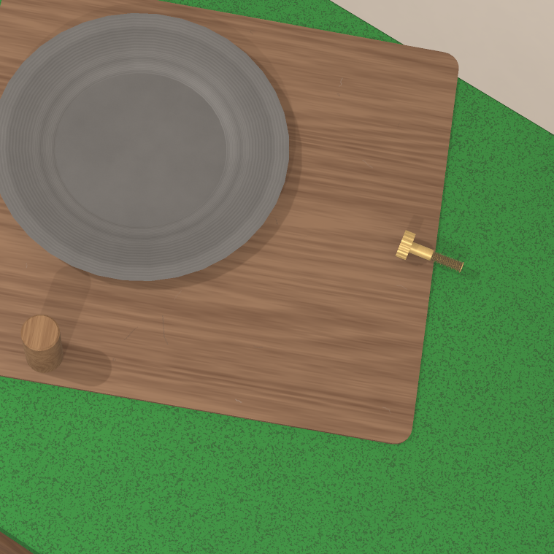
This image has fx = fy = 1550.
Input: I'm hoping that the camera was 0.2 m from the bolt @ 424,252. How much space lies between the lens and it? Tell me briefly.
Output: The depth of the bolt @ 424,252 is 1.32 m.
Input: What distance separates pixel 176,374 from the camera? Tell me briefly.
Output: Pixel 176,374 sits 1.28 m from the camera.
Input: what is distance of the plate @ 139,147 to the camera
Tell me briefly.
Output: The plate @ 139,147 has a depth from the camera of 1.34 m.
